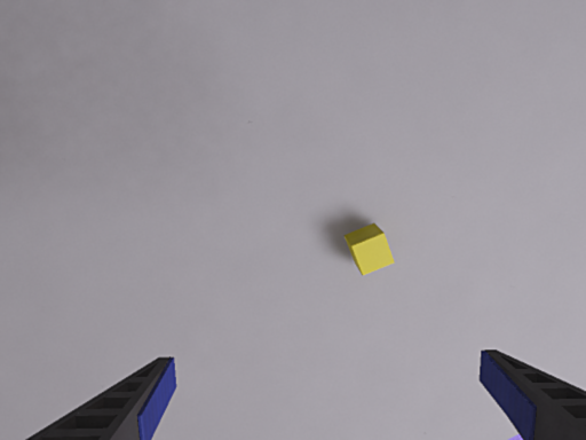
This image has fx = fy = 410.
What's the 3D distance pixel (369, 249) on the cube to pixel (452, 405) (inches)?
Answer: 6.5 inches
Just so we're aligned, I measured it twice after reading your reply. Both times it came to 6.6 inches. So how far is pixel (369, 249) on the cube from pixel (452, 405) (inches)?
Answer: 6.6 inches
